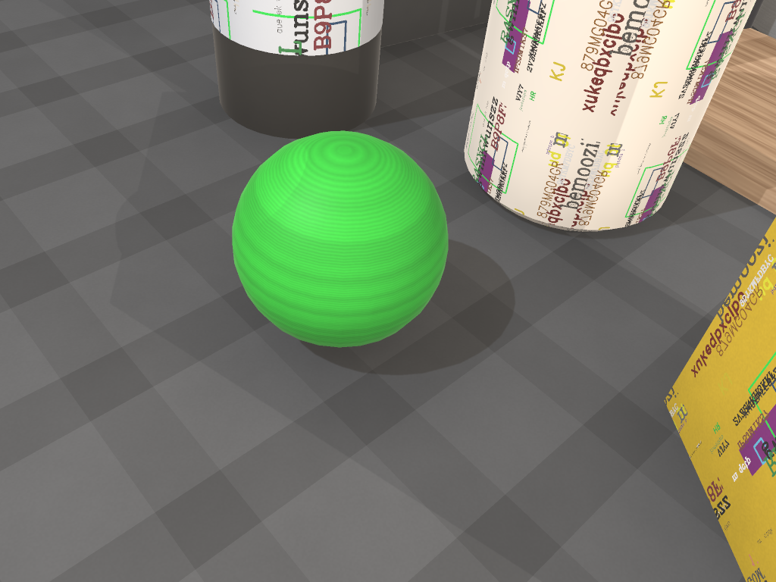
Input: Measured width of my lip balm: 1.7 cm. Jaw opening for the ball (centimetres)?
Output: 6.3 cm
